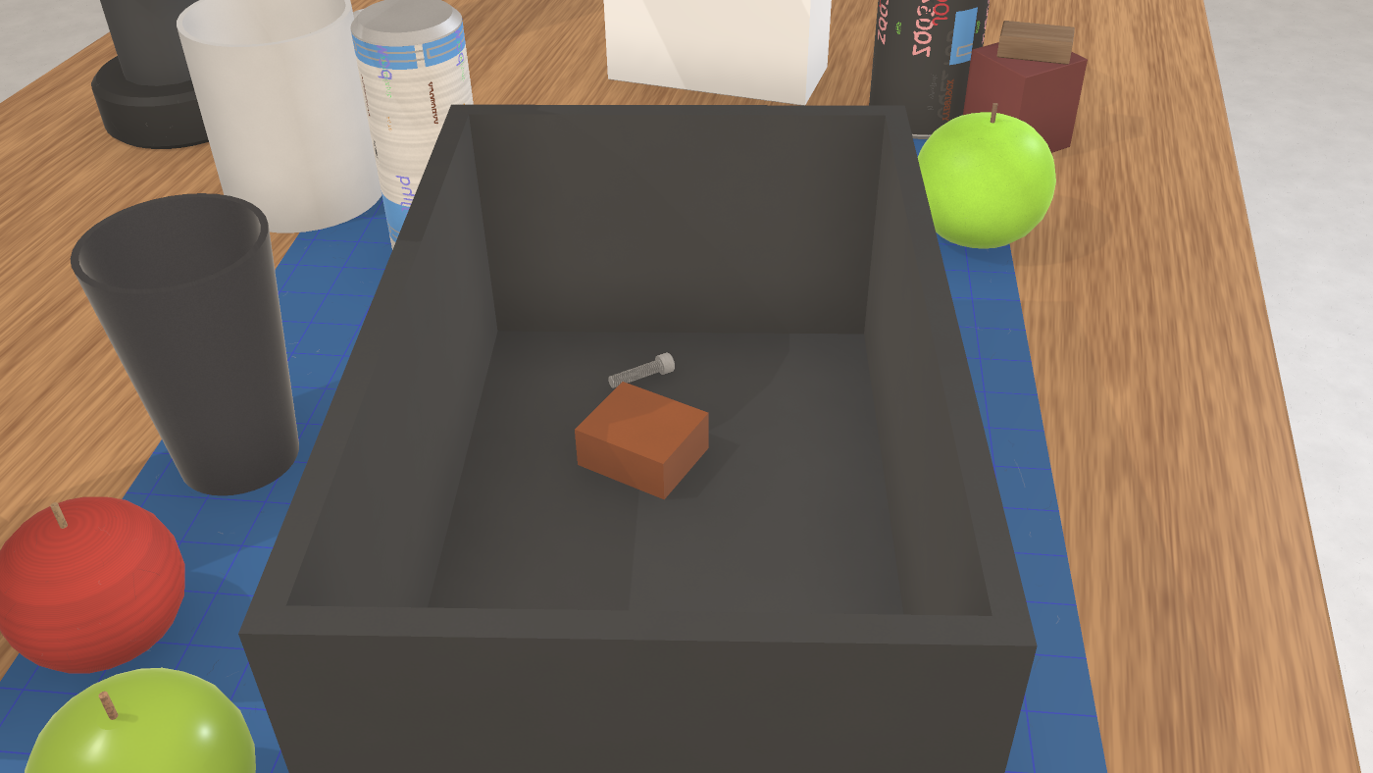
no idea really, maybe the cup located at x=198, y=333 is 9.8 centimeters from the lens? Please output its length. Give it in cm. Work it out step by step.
Distance from the camera ≈ 51.4 cm
Edges: (147, 201), (287, 469)
Apparent size = √((287 - 147)² + (469 - 201)²) = 302 px
Focal length ≈ 1230 px
Physical size = distance from the camera × apparent size / focal length = 51.4 × 302 / 1230 = 12.6 cm
